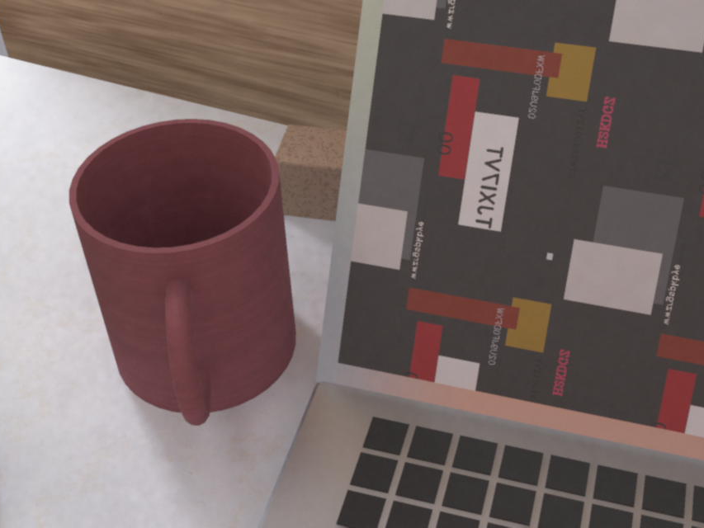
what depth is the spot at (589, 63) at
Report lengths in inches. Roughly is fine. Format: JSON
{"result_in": 16}
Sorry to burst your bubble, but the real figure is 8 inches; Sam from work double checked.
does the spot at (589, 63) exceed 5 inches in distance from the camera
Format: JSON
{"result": true}
